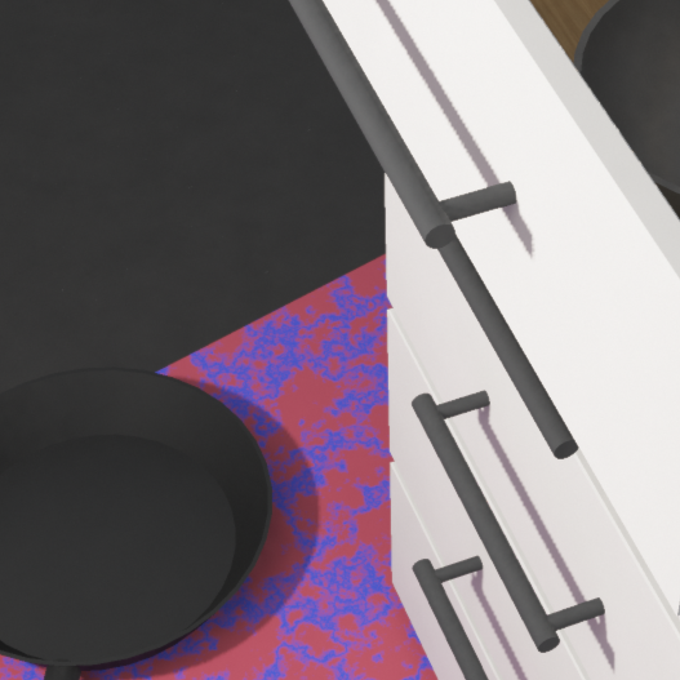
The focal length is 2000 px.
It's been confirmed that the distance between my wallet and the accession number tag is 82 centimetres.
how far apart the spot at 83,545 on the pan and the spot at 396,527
22.8 centimetres
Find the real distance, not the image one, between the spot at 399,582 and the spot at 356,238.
116.3 centimetres
